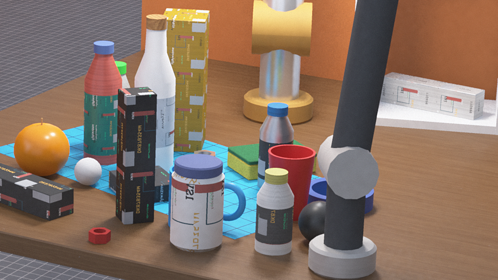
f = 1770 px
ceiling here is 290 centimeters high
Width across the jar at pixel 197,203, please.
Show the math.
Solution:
Depth ≈ 231.0 cm
Opposite edges: (171, 202), (223, 203)
Size in the image = √((223 - 171)² + (203 - 202)²) = 52 px
Physical size = depth · size in the image / focal length = 231.0 · 52 / 1770 = 6.8 cm
